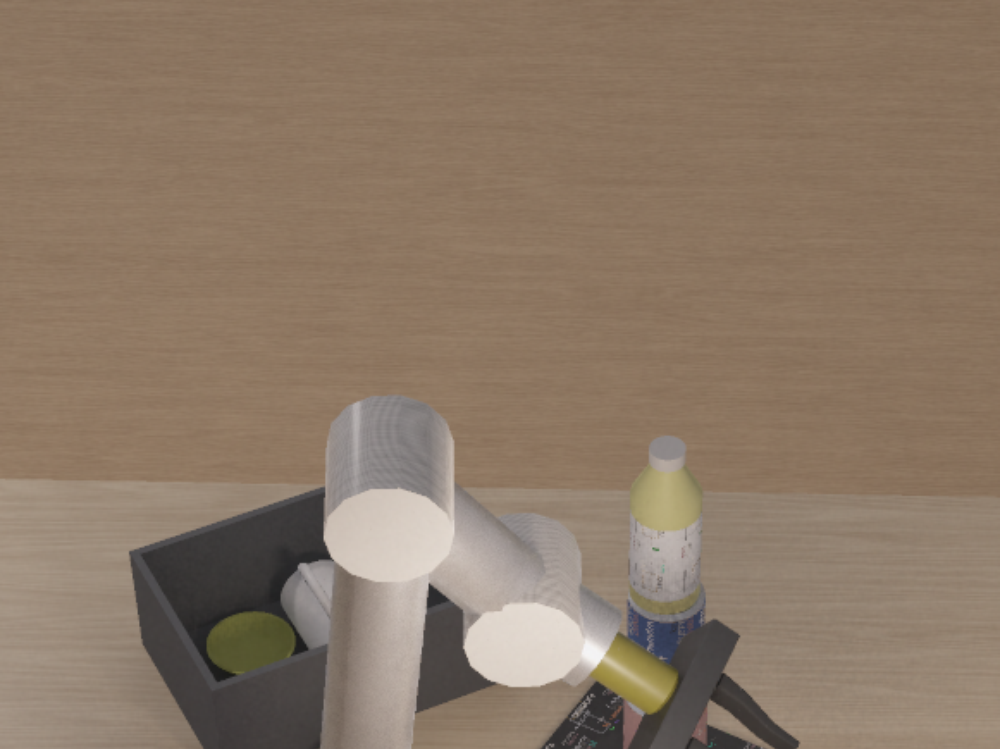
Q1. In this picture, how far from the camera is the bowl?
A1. The bowl sits about 2.98m away.

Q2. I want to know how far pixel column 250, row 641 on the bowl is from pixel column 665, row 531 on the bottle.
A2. Roughly 0.55m.

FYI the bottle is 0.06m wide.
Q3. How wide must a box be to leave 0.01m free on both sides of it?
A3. That comes to 0.08m.

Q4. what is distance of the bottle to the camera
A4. Depth: 2.68m.

